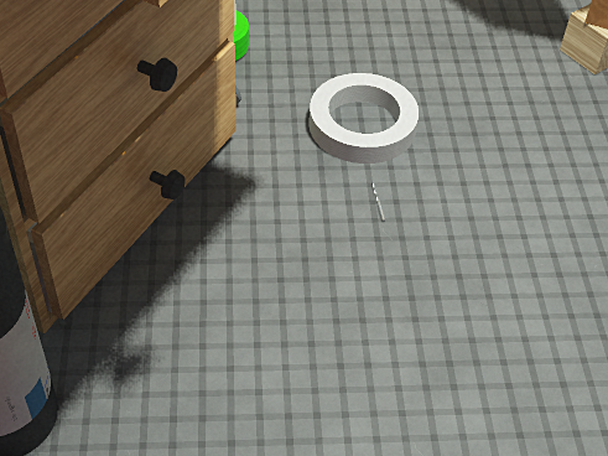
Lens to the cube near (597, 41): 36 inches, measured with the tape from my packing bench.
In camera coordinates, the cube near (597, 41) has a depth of 36 inches.
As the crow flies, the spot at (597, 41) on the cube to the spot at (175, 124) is 16.4 inches.
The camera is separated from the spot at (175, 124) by 29.3 inches.
